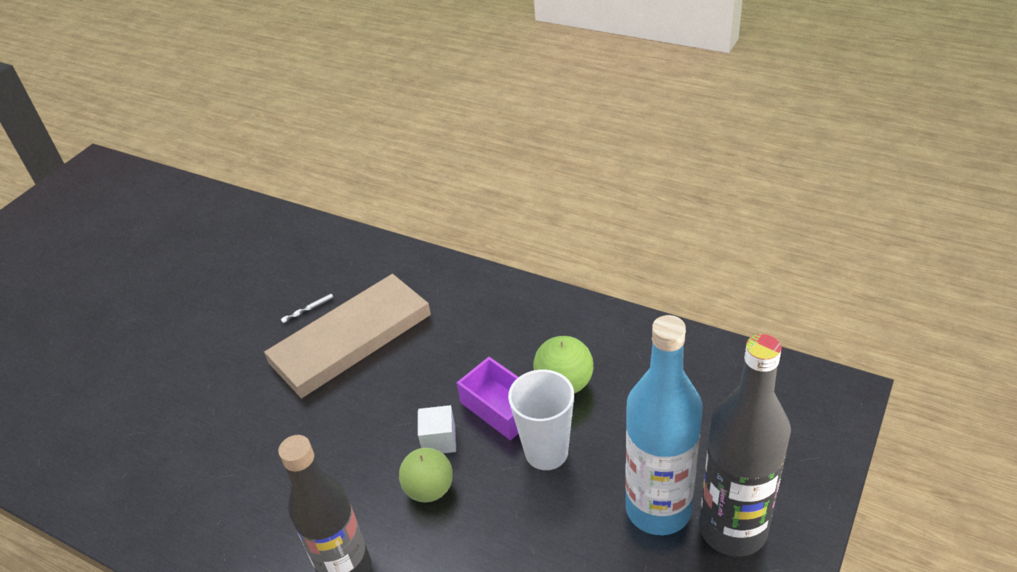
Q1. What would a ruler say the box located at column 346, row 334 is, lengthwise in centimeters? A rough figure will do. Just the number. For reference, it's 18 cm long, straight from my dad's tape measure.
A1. 18

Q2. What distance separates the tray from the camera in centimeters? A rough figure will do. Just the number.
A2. 94

